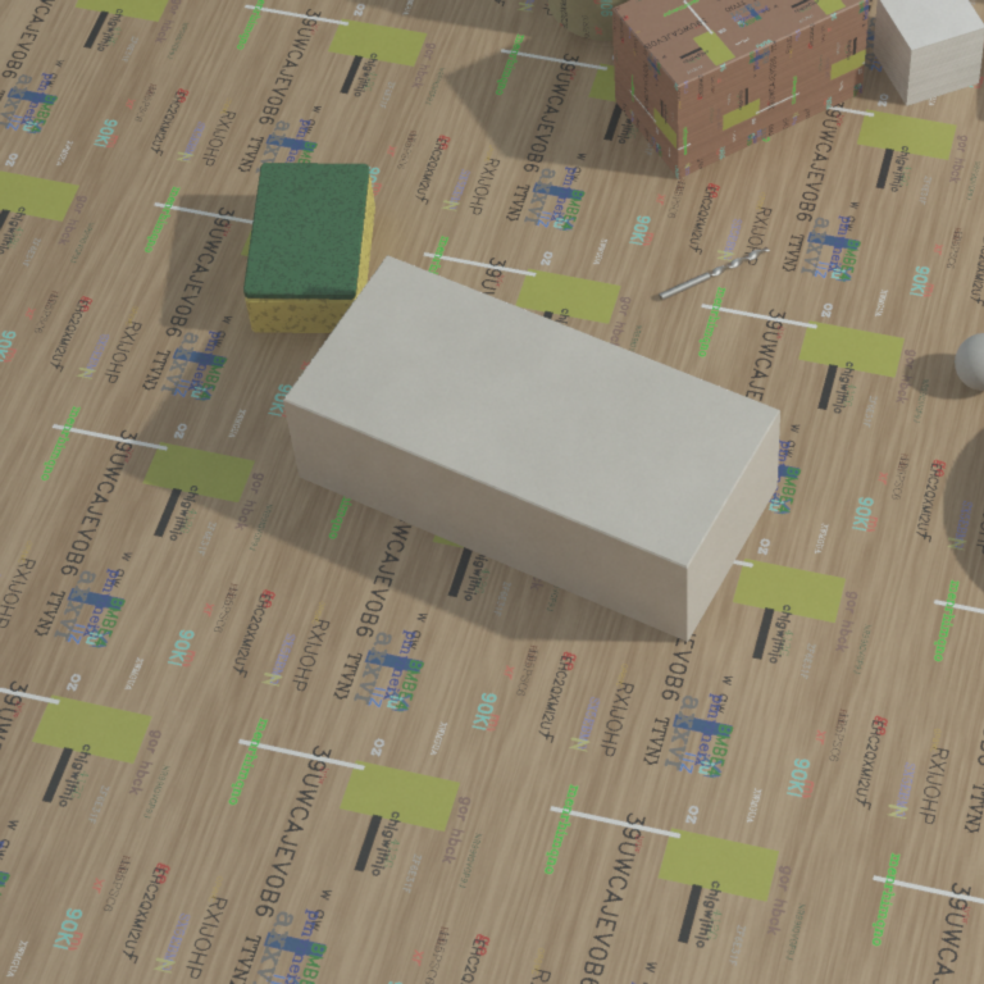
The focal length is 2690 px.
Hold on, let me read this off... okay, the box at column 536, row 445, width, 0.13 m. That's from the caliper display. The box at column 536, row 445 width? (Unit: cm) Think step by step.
Real span = 13.0 cm (given)
There's nothing to calculate: the width is 13.0 cm.
